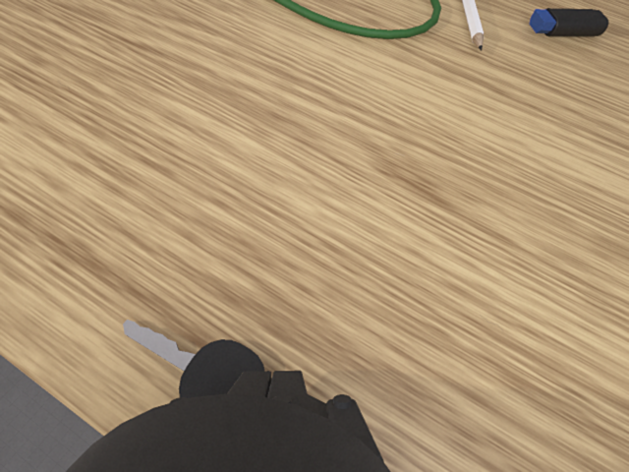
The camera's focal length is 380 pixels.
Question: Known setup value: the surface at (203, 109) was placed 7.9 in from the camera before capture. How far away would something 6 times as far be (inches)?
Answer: 47.4 in

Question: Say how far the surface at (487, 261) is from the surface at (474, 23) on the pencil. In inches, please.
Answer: about 7.2 in

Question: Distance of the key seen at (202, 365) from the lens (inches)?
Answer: about 5.1 in

